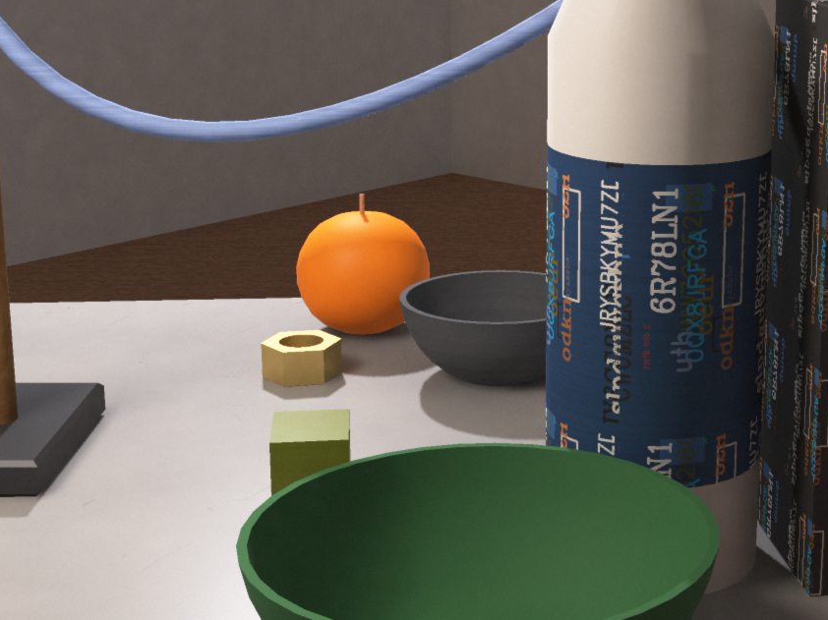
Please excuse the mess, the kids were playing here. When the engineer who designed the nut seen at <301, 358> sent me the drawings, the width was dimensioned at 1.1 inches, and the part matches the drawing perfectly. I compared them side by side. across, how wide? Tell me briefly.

1.1 inches

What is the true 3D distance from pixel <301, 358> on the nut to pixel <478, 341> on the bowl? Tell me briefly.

Straight line: 2.6 inches.

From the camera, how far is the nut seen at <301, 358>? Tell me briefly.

The depth is 22.5 inches.

